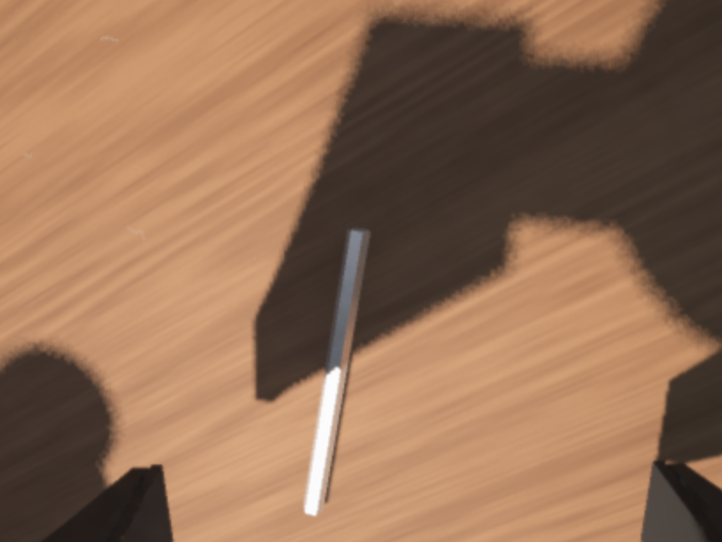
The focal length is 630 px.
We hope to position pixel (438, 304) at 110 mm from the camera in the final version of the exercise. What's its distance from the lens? Approximately 118 mm
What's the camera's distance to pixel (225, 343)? Approximately 128 mm
